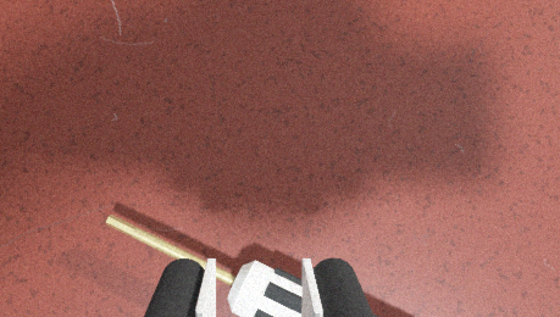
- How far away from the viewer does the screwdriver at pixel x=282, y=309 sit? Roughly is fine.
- around 0.18 meters
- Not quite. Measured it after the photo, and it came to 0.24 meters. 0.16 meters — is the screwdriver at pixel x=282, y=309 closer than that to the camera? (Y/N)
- N
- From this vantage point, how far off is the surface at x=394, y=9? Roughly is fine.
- around 0.28 meters
